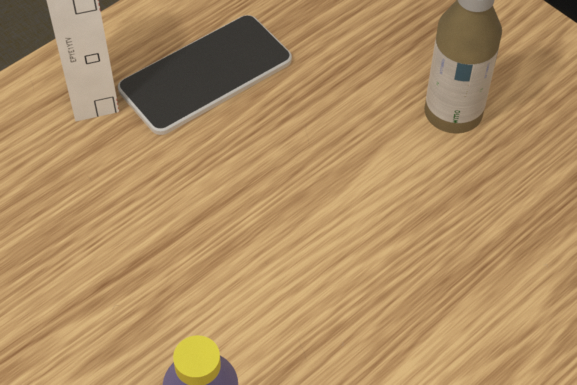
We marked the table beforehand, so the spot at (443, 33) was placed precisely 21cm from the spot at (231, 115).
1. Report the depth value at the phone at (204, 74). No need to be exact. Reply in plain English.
102cm.
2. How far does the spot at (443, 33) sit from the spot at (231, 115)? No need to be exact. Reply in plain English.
Using the given value, 21cm.
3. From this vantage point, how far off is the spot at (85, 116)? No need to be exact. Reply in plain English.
100cm.
